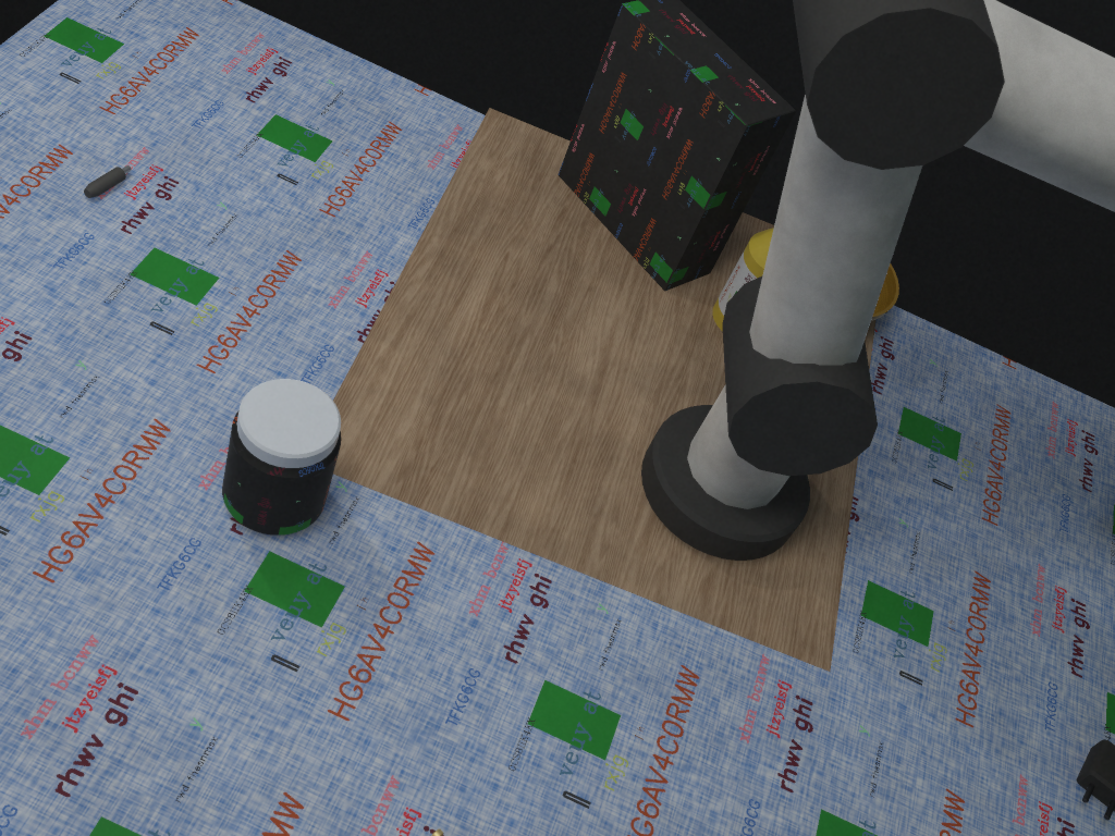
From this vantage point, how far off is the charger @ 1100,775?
Roughly 97.8 cm.

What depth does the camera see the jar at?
Roughly 85.7 cm.

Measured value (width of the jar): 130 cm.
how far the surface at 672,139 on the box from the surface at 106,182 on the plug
Roughly 48.3 cm.

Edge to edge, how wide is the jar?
That 130 cm doesn't fit this picture. I'd estimate 7.2 cm.

